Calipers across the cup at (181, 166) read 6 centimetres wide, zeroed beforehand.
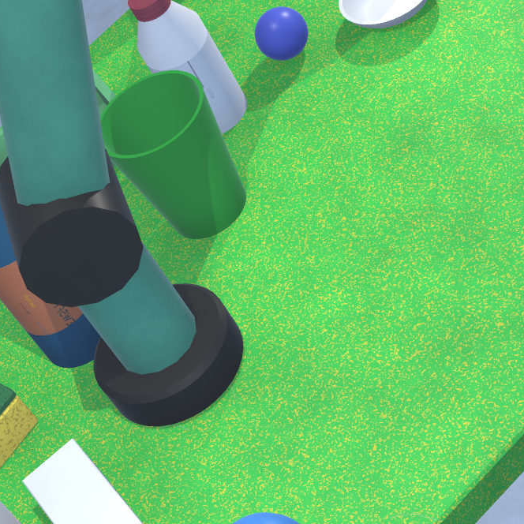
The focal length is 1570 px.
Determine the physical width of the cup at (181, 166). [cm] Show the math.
Physical size = 6.0 cm (given)
No estimate is needed, so the answer is 6.0 cm.
